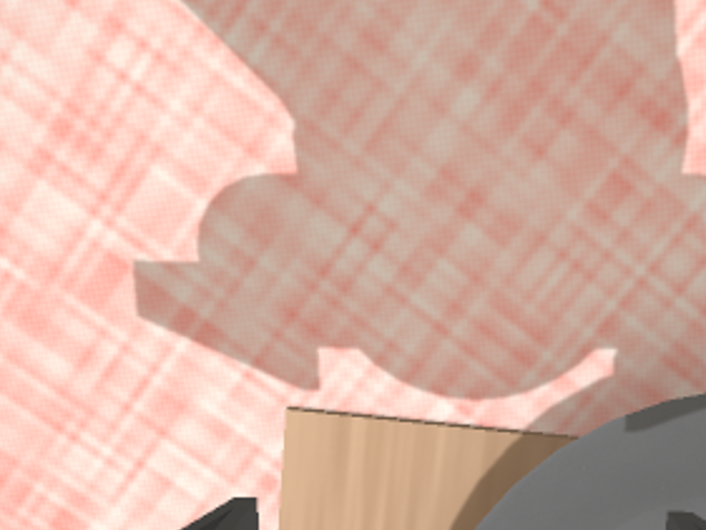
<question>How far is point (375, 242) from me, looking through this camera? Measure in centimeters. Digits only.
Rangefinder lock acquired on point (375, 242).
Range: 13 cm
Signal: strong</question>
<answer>13</answer>
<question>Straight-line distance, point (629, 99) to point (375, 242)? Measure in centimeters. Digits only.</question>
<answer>6.2</answer>
